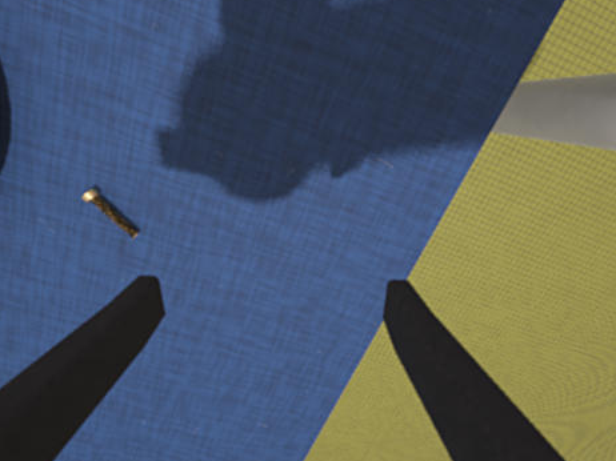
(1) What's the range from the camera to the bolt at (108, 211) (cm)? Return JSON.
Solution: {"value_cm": 24.8}
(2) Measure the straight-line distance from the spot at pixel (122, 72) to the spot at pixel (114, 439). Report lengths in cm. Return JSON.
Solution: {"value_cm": 36.9}
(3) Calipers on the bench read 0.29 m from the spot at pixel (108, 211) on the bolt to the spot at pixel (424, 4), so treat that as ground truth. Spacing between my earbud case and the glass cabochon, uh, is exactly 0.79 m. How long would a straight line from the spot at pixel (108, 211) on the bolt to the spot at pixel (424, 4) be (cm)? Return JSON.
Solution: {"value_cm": 29}
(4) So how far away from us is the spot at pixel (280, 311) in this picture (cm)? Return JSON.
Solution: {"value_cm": 32.5}
